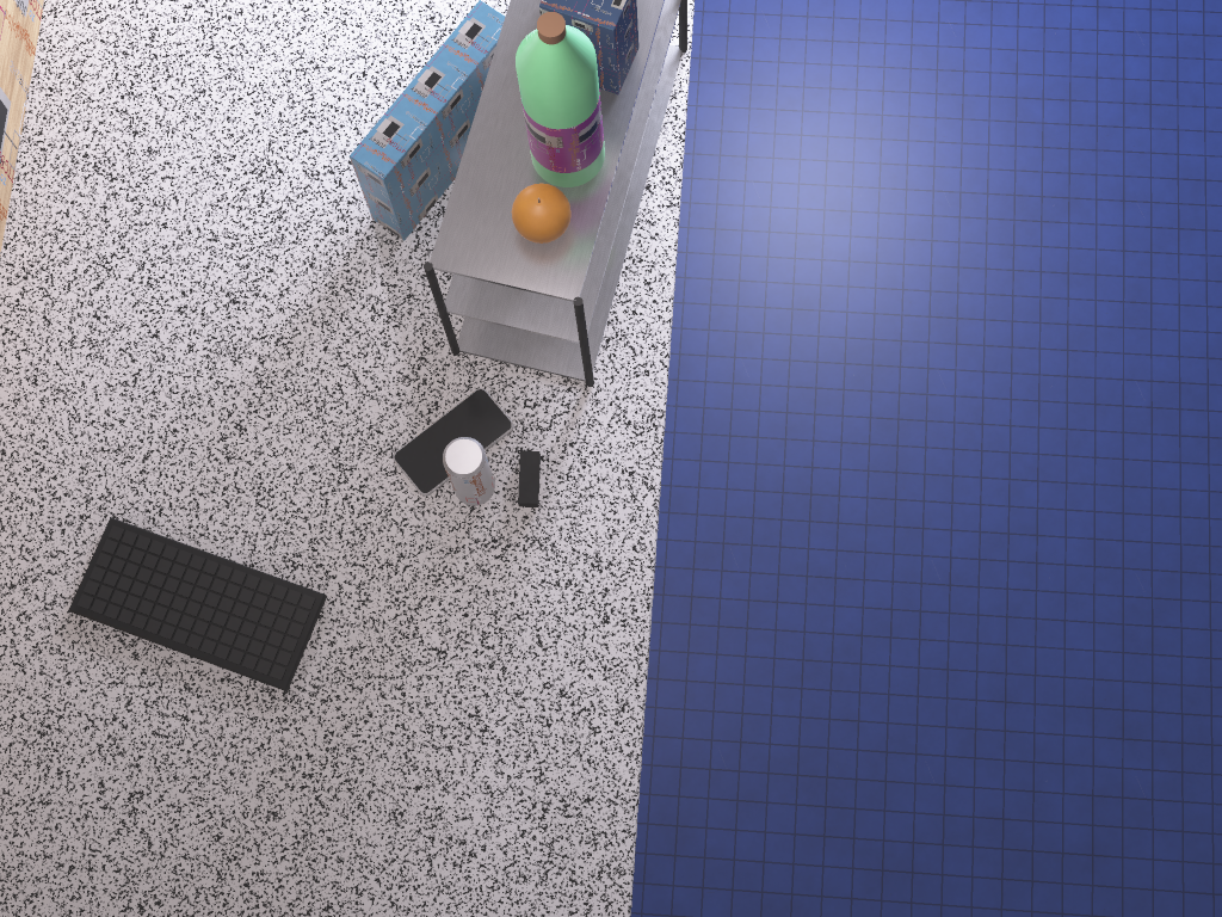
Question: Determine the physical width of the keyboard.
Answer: 0.4ft

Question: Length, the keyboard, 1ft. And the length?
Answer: 1ft

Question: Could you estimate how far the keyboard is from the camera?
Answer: 8.5ft

